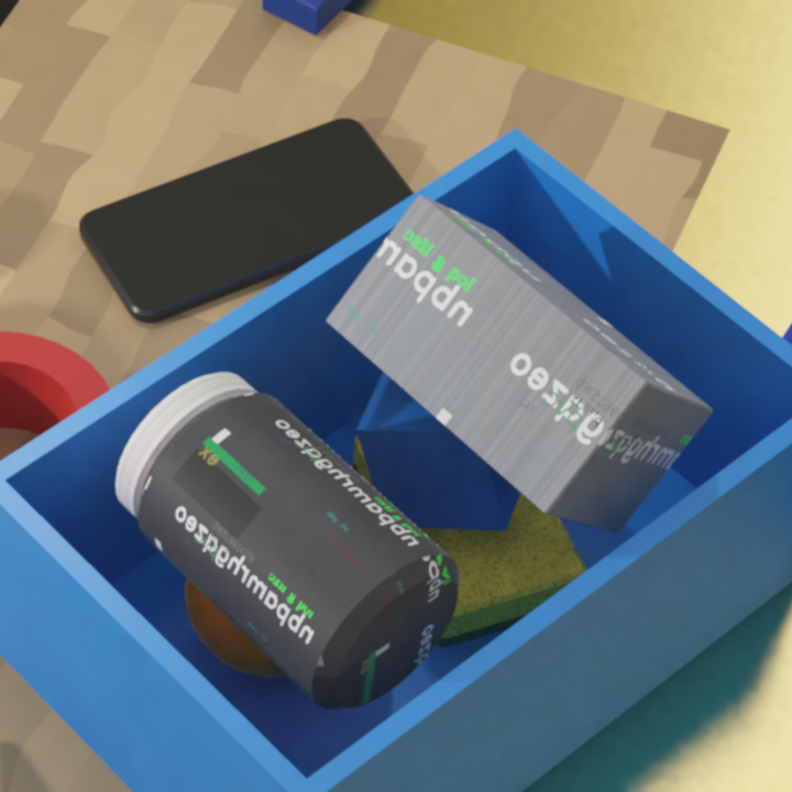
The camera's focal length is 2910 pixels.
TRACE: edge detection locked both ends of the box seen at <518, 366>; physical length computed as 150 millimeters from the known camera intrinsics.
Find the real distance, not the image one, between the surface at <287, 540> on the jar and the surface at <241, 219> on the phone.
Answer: 333 millimeters
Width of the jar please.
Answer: 76 millimeters
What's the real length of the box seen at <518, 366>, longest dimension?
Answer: 150 millimeters
